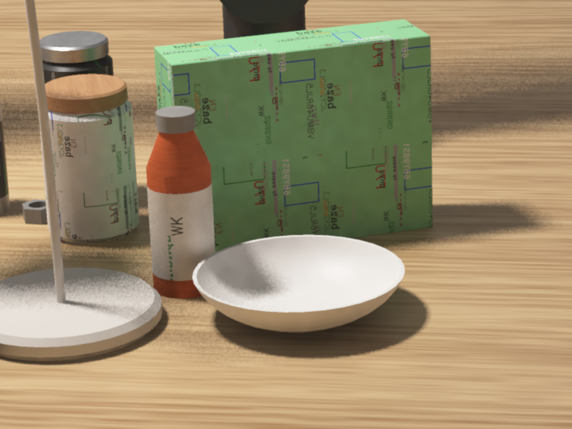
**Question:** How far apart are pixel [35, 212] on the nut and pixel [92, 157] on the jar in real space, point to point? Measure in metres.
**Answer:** 0.11 m.

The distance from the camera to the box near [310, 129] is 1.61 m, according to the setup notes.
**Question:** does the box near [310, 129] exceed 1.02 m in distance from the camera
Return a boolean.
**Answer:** True

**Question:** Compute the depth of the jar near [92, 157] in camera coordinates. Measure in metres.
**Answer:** 1.63 m.

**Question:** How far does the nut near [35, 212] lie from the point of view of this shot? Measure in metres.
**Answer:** 1.71 m.

